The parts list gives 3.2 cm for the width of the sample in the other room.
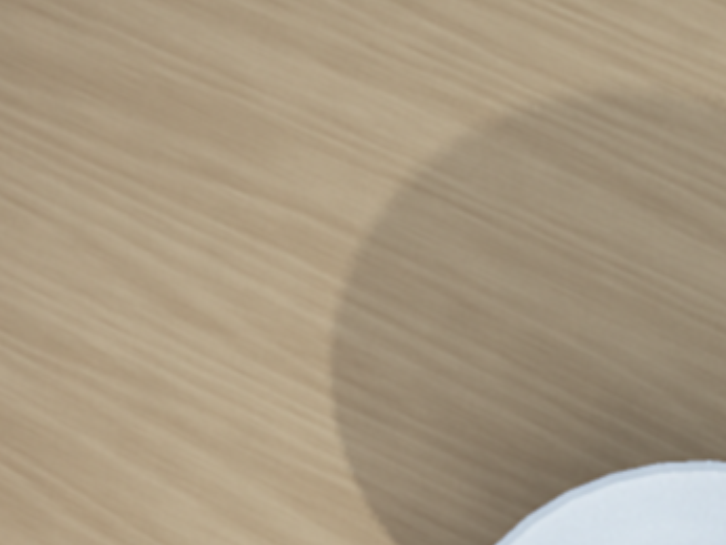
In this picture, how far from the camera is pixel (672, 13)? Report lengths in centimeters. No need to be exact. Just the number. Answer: 35
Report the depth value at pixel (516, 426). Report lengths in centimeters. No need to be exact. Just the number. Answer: 37
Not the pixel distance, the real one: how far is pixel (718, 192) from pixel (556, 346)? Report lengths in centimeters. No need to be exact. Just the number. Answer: 7
